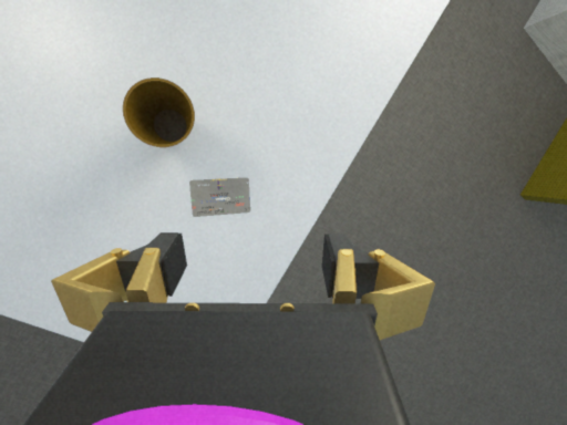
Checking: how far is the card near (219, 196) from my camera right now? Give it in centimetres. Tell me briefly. Its depth is about 42 cm.
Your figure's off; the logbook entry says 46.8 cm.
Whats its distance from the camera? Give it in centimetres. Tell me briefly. That's 46.8 cm.
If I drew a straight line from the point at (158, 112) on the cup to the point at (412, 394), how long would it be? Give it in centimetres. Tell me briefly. Straight line: 207.1 cm.
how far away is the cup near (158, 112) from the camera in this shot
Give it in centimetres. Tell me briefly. It's 41.7 cm away.
